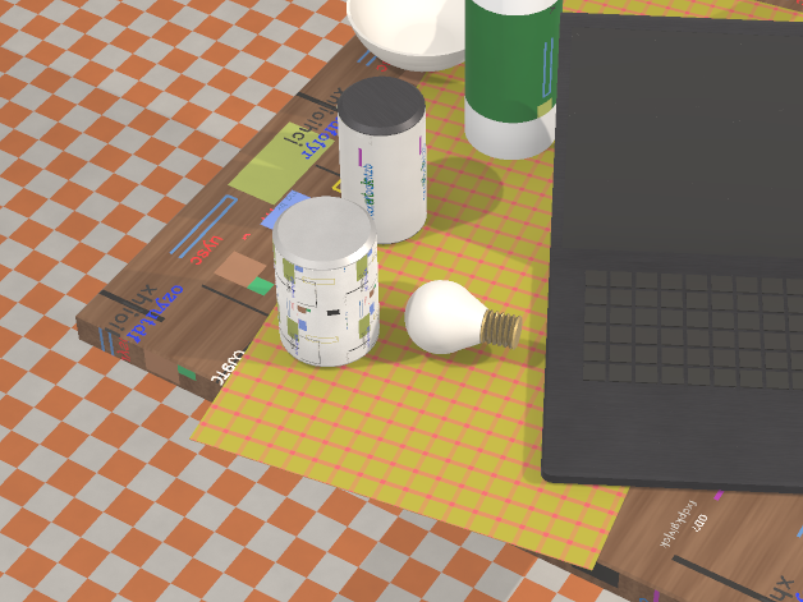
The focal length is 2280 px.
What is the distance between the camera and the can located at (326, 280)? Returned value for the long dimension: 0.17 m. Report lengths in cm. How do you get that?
Real span = 17.0 cm (as stated)
Opposite edges: (323, 197), (328, 365)
Span in pixels = √((328 - 323)² + (365 - 197)²) = 168 px
Depth = focal length × real span / span in pixels = 2280 × 17.0 / 168 = 230.7 cm
